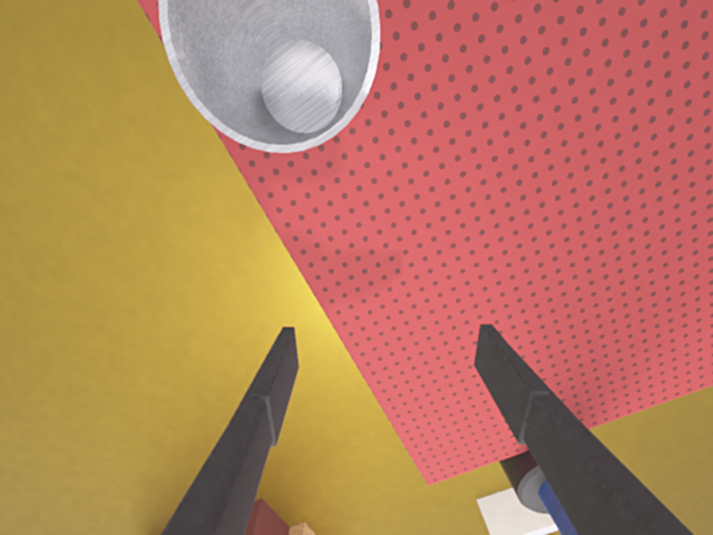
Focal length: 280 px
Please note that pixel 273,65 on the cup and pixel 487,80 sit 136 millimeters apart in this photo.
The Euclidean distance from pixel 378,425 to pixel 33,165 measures 1739 millimeters.
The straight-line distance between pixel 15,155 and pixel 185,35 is 1396 millimeters.
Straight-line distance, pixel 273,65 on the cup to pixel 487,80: 136 millimeters.
